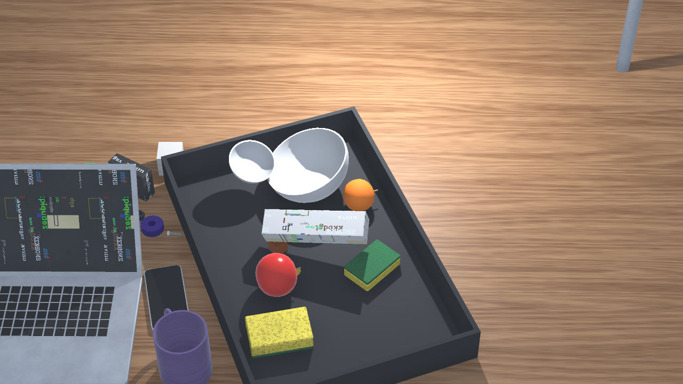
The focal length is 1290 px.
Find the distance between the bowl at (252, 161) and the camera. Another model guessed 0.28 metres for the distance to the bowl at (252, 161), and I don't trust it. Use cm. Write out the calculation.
True size ≈ 8.8 cm
Edge pixels: (229, 161), (275, 161)
Size in the image = 275 - 229 = 46 px
Depth = focal length × true size / size in the image = 1290 × 8.8 / 46 = 246.8 cm
